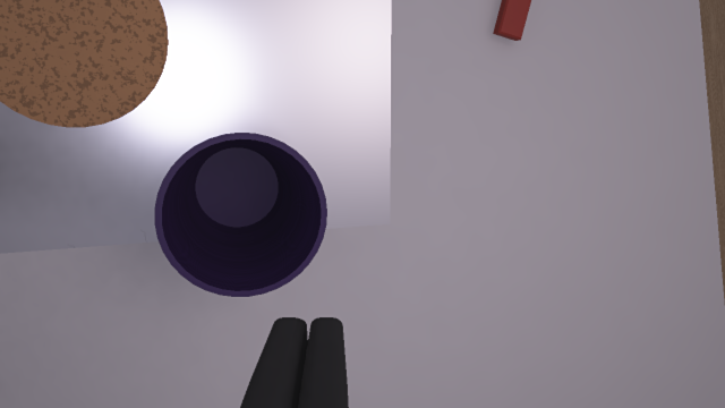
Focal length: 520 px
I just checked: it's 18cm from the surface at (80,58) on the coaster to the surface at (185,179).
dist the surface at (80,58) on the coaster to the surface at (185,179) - 18cm
